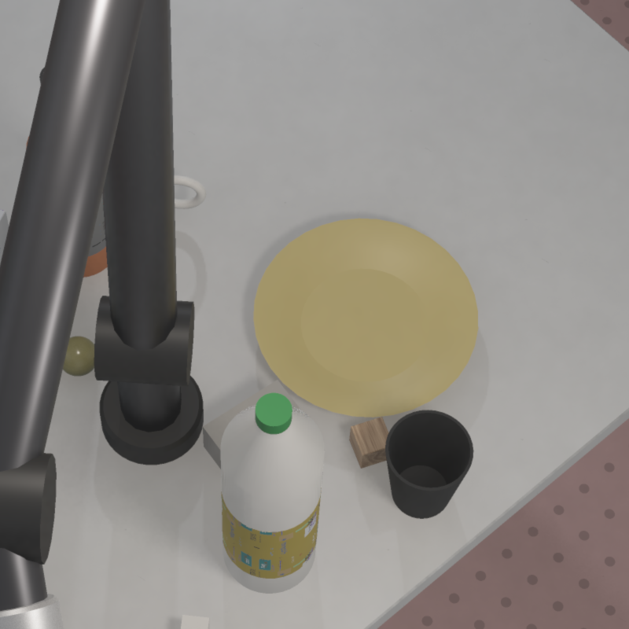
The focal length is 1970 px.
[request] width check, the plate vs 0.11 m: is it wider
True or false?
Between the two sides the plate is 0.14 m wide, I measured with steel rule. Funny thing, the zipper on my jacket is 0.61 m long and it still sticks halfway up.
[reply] true
